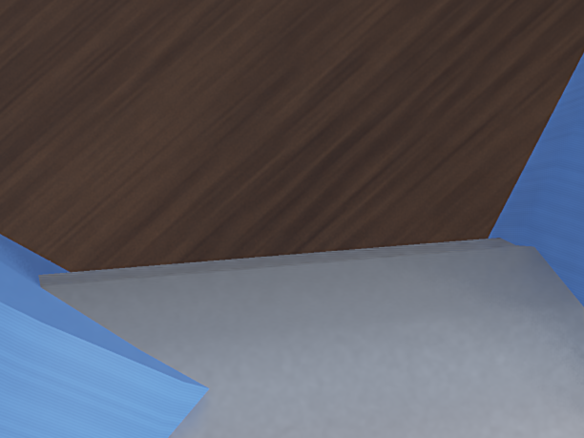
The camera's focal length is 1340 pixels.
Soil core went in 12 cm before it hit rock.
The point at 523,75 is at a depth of 60 cm.
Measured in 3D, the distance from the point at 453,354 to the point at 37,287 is 6 cm.
